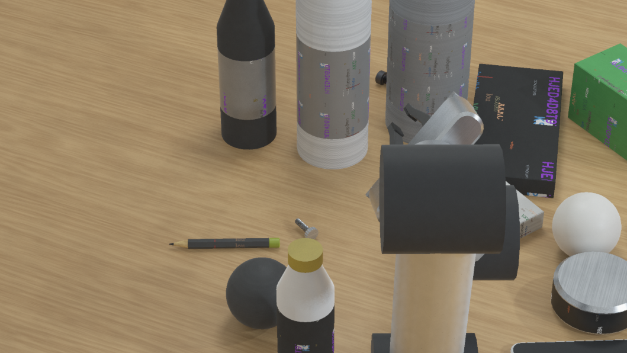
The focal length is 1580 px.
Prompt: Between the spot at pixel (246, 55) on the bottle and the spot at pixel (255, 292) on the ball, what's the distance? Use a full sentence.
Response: The distance from the spot at pixel (246, 55) on the bottle to the spot at pixel (255, 292) on the ball is 290 mm.

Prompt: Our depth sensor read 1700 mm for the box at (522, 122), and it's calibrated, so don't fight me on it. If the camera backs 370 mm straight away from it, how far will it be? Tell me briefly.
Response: Going by the figure you gave, it's 2070 mm.

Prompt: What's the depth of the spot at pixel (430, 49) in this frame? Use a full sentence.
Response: Measured from the camera, the spot at pixel (430, 49) is 1626 mm away.

